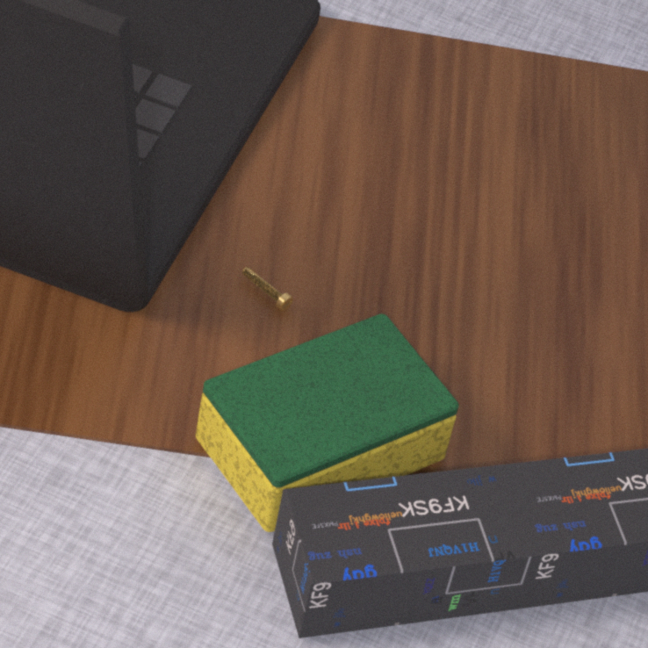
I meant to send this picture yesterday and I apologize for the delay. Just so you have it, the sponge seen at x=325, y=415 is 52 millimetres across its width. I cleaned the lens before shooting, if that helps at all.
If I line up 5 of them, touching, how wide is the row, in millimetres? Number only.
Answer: 260
